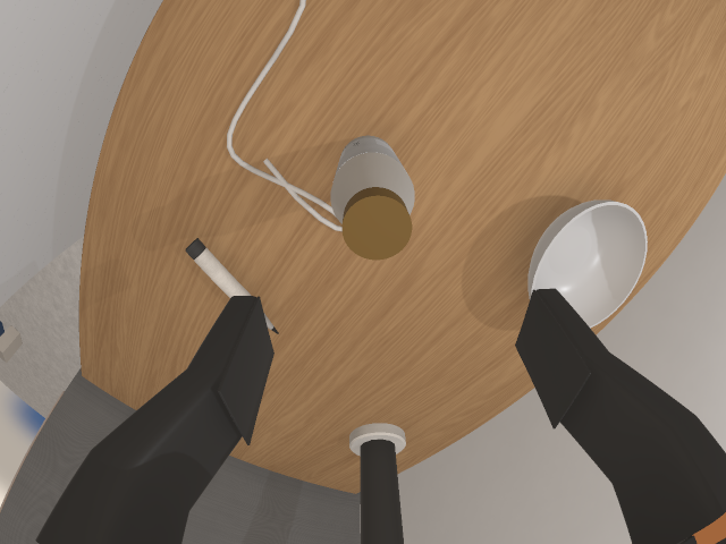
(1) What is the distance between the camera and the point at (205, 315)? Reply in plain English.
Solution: Approximately 339 mm.
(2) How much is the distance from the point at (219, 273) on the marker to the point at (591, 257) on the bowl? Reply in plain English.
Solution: Just about 400 mm.
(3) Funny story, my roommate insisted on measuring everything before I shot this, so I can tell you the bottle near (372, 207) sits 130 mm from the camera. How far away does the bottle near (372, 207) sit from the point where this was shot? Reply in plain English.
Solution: 130 mm.
